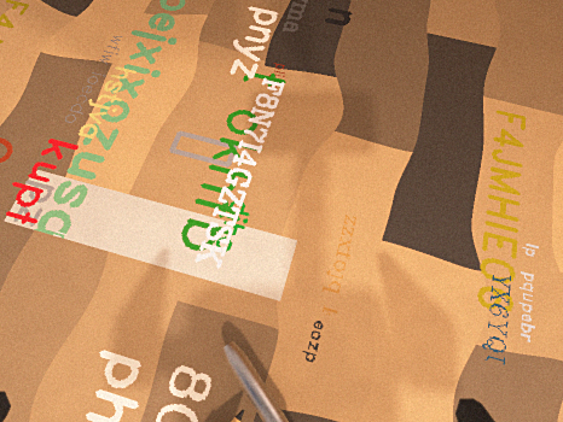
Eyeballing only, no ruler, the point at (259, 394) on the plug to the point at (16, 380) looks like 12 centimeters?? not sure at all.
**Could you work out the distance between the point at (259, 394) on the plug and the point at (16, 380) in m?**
0.108 meters

